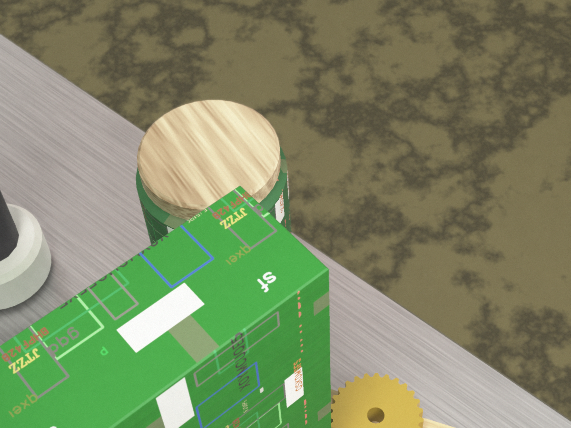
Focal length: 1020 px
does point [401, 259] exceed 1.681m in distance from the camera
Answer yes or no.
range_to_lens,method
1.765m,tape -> Yes.
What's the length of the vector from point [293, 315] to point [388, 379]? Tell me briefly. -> The distance from point [293, 315] to point [388, 379] is 0.226m.
